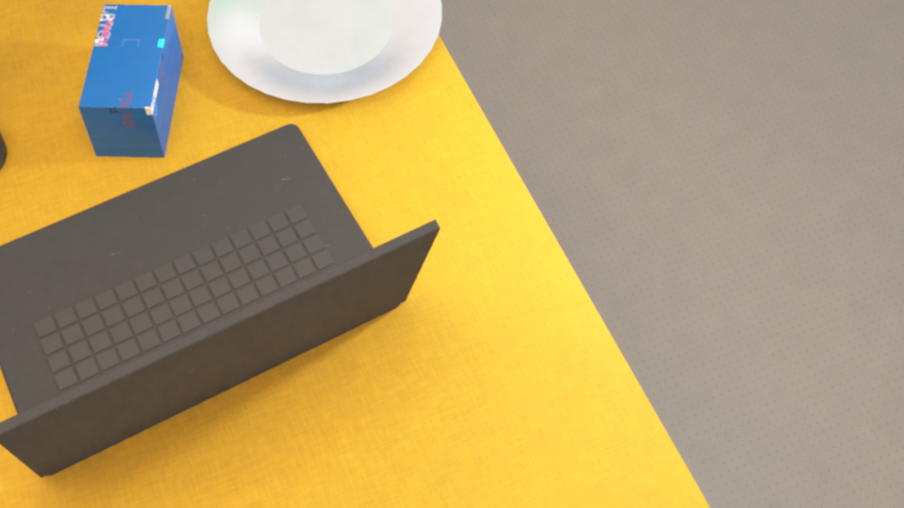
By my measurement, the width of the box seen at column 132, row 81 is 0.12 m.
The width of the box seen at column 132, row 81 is 0.12 m.
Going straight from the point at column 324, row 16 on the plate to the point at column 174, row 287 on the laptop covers 0.461 m.
